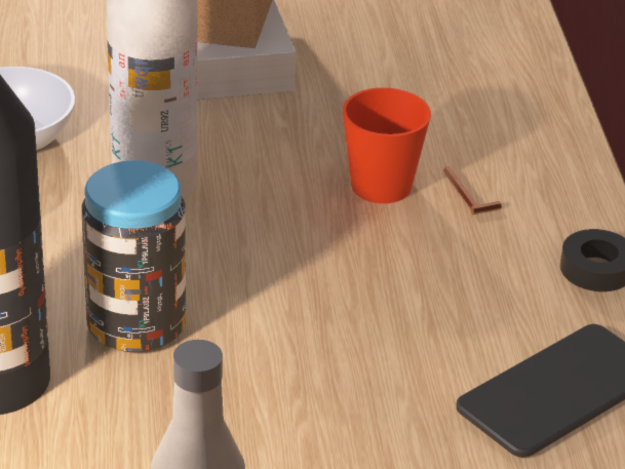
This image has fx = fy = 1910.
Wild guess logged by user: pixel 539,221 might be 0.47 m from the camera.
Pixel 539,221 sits 1.67 m from the camera.
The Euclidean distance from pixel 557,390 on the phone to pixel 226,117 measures 0.47 m.
